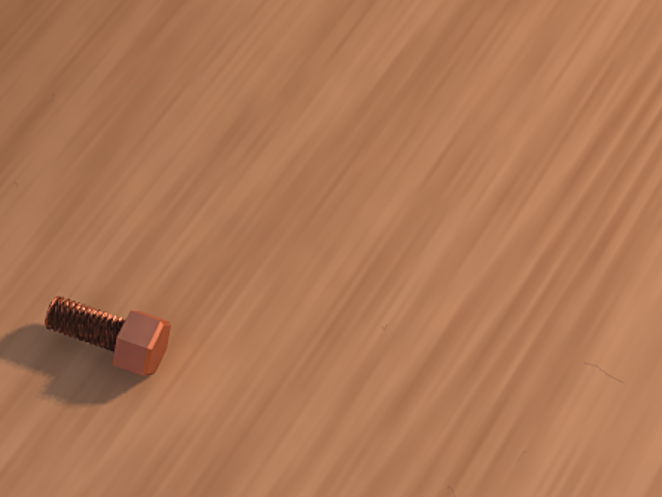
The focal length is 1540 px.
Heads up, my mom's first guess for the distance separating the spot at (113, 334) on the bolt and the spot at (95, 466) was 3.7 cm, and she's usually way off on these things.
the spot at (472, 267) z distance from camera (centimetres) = 44.2
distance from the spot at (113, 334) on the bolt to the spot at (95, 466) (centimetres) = 3.6
